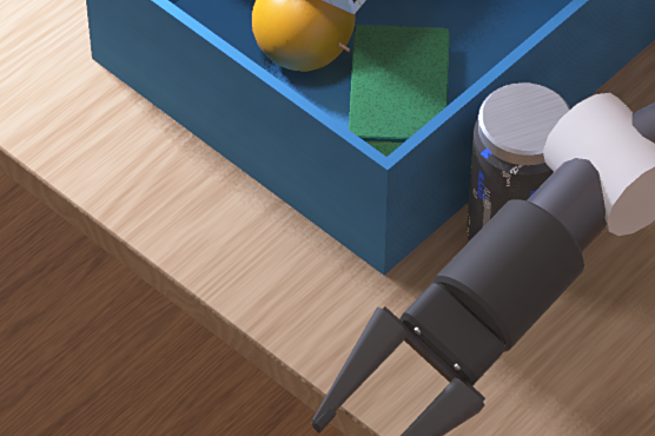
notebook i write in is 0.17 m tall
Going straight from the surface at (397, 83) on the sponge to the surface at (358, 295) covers 0.17 m.
